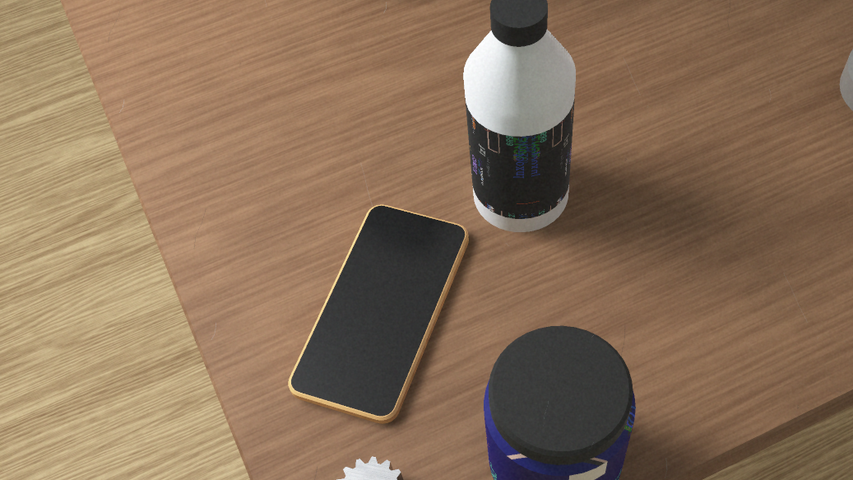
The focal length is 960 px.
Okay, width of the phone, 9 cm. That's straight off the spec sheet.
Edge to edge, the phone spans 9 cm.
